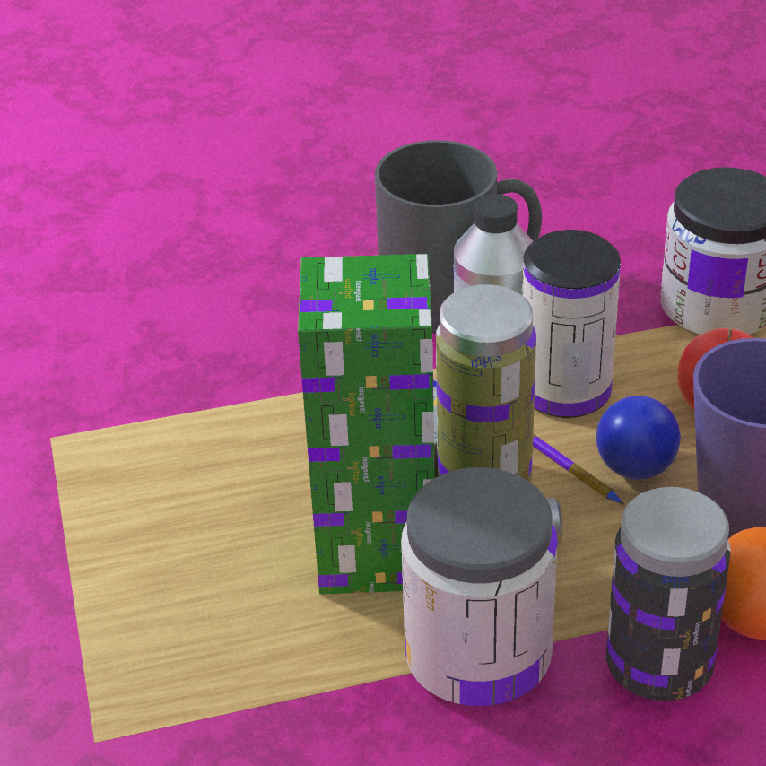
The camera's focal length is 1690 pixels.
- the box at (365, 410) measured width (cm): 7.4
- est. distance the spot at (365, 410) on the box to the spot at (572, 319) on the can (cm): 21.8
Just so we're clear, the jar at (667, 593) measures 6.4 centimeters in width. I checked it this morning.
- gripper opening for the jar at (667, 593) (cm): 6.4
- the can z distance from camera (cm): 114.5
